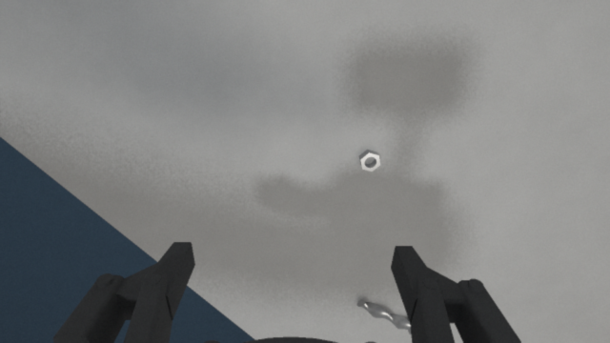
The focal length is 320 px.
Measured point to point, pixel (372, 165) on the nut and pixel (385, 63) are 0.069 m apart.
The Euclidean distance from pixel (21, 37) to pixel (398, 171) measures 0.25 m.
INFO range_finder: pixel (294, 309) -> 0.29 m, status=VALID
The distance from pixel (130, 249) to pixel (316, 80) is 1.483 m.
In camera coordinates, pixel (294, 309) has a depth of 0.29 m.
